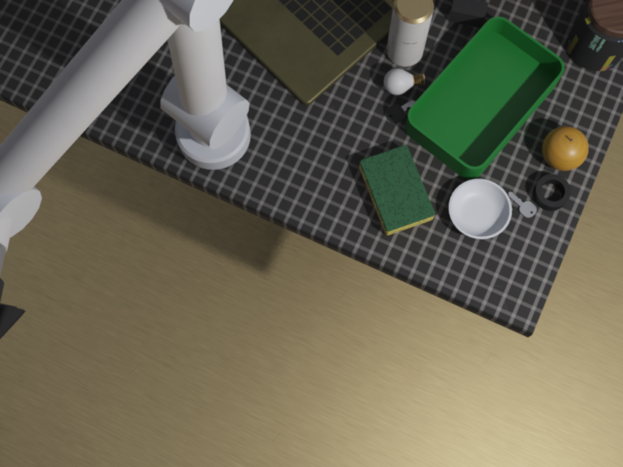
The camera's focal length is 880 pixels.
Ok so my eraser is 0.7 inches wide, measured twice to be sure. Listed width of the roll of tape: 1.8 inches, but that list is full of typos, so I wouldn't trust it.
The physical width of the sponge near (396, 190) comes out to 2.9 inches.
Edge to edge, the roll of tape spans 2.1 inches.
